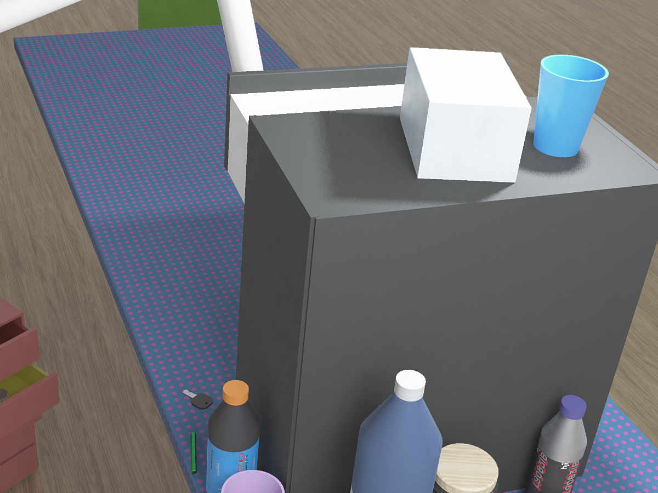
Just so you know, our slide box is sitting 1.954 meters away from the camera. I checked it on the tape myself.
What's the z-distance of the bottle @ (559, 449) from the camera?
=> 1.198 meters.
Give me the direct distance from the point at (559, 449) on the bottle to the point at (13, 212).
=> 2.669 meters.
